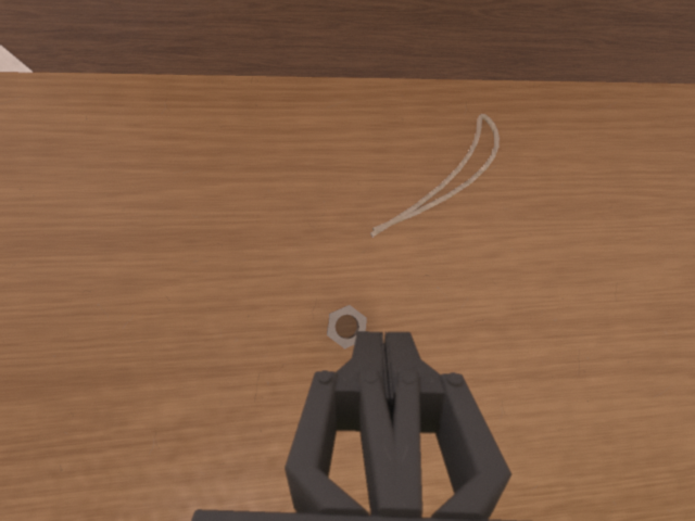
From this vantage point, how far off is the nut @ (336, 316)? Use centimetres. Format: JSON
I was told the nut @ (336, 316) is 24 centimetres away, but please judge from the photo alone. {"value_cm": 32.6}
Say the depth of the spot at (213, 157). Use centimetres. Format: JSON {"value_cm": 36.1}
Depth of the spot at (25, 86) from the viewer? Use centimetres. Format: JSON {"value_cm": 35.3}
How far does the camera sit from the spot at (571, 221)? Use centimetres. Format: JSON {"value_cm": 39}
